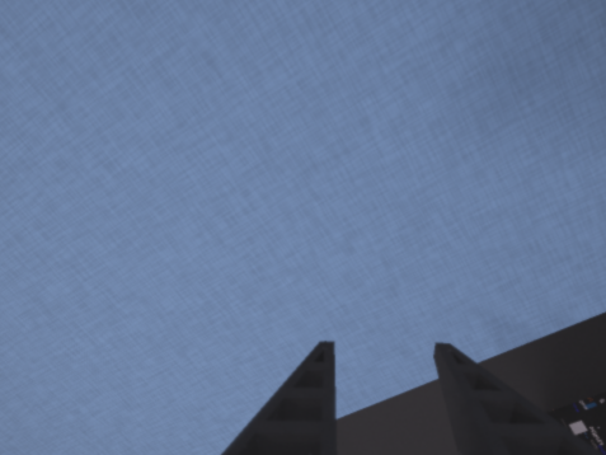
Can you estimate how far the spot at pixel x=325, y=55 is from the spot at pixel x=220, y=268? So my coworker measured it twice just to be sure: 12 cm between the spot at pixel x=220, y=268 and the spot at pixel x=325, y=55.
12 cm
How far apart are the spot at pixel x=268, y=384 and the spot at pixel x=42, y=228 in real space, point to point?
15 cm
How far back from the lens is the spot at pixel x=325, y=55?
17 cm
